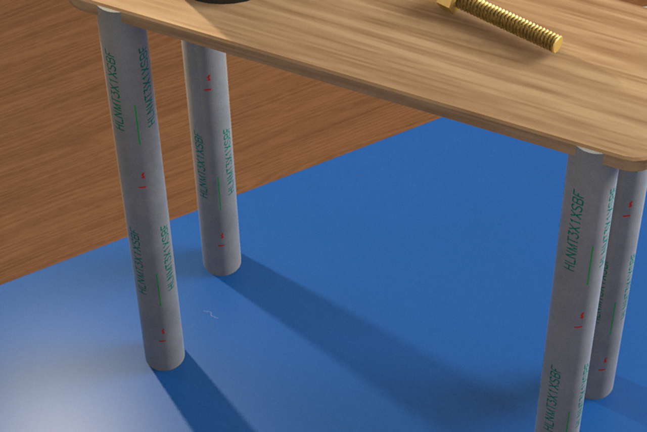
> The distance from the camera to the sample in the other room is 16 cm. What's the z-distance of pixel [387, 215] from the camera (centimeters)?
105.9
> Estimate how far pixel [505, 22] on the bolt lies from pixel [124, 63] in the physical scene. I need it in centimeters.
17
